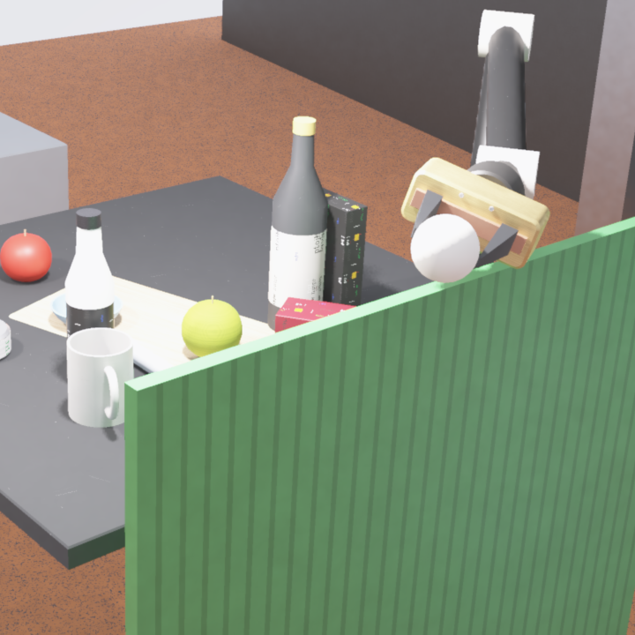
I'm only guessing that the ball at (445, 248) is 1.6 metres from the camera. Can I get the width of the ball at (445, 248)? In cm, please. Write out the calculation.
Depth ≈ 133.6 cm
Opposite edges: (411, 248), (479, 248)
Apparent size = 479 - 411 = 68 px
Focal length ≈ 1390 px
Physical size = depth * apparent size / focal length = 133.6 * 68 / 1390 = 6.5 cm
